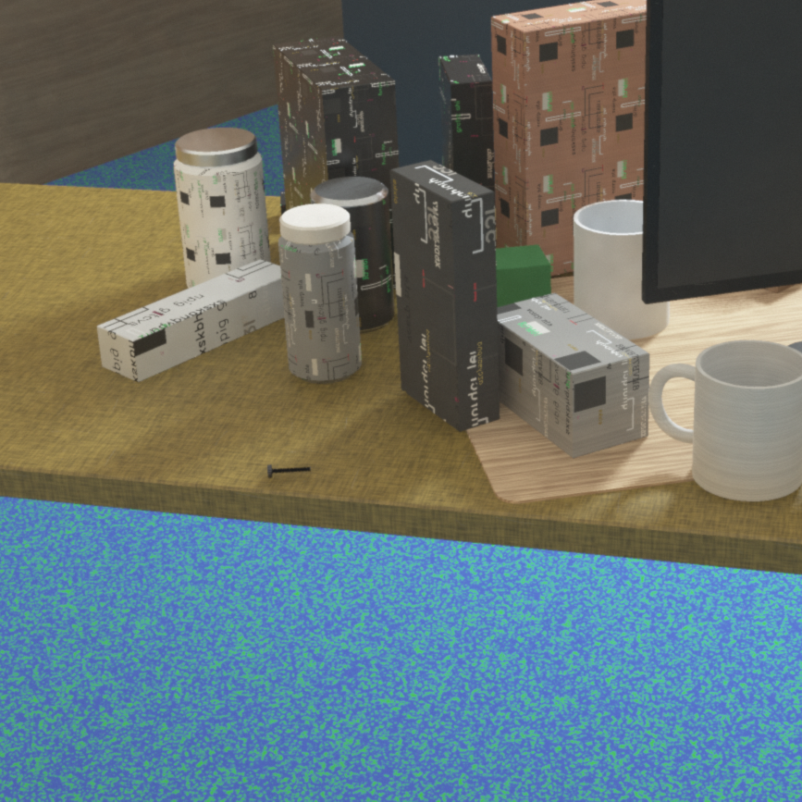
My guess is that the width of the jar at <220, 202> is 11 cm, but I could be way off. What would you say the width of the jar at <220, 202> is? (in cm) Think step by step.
Distance from the camera ≈ 153.7 cm
Edge pixels: (178, 210), (265, 201)
Span in the image = √((265 − 178)² + (210 − 201)²) = 87 px
Focal length ≈ 1730 px
True span = distance from the camera × span in the image / focal length = 153.7 × 87 / 1730 = 7.7 cm
